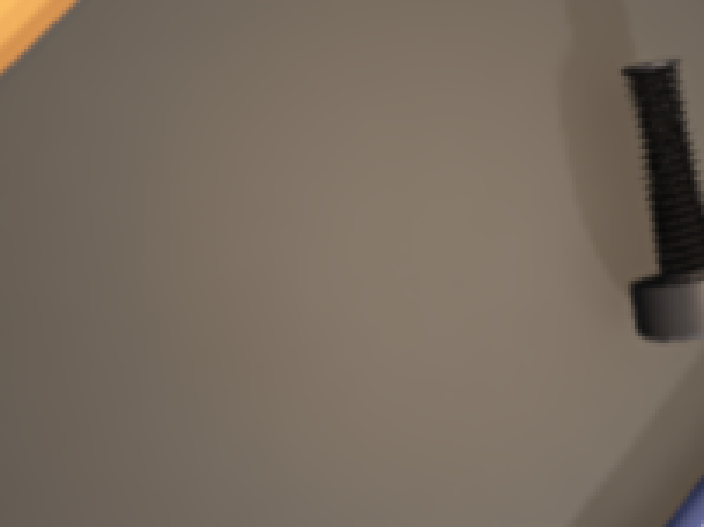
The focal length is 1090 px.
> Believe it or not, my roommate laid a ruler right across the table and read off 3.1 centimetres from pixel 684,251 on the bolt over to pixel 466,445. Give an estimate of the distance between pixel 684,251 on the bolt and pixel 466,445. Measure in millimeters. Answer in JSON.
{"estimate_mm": 31}
